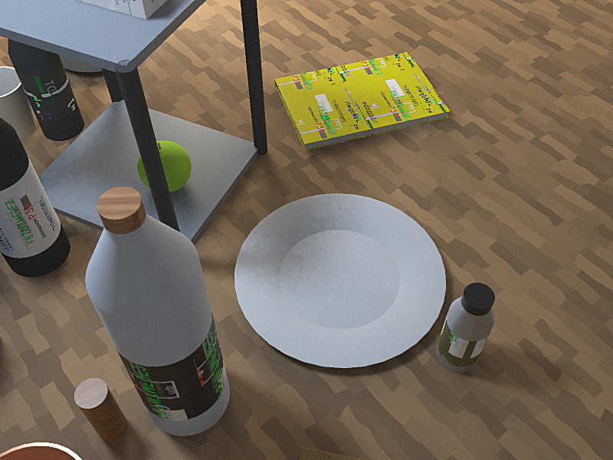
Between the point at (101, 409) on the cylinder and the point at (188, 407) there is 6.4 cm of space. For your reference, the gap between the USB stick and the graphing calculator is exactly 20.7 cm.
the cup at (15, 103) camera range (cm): 69.5
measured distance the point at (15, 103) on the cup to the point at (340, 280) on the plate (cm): 41.3
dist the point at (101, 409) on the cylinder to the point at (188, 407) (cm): 6.4
